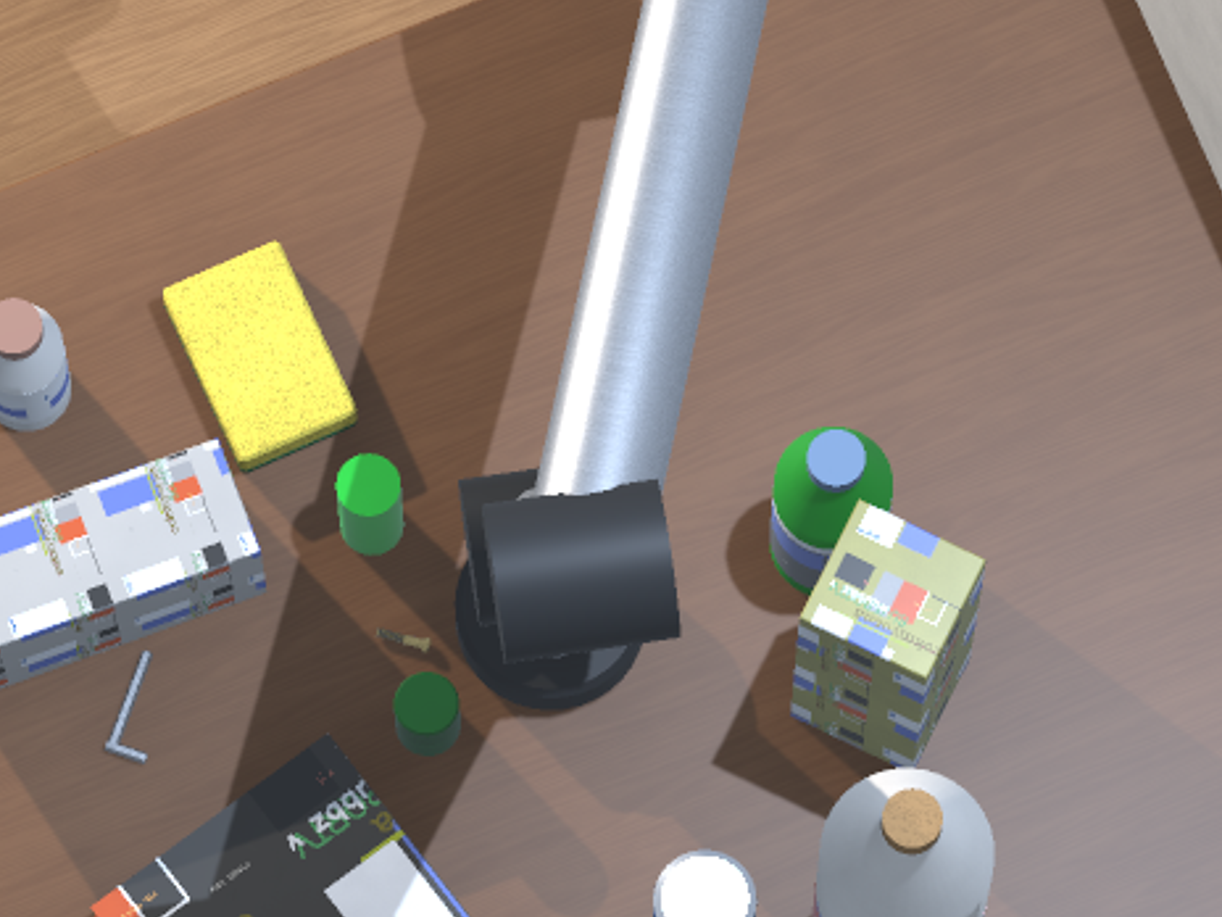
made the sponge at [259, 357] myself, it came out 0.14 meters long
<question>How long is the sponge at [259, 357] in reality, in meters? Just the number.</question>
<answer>0.14</answer>
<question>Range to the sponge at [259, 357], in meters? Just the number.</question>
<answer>6.2</answer>
